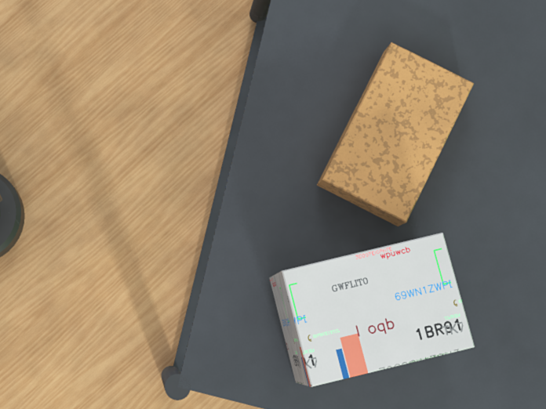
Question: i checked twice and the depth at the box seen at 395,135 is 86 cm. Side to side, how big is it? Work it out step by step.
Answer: Depth ≈ 86.0 cm (from the question)
Endpoints: (353, 113), (438, 156)
Apparent size = sqrt((438 - 353)^2 + (156 - 113)^2) = 95 px
Focal length ≈ 1100 px
Physical size = depth * apparent size / focal length = 86.0 * 95 / 1100 = 7.4 cm
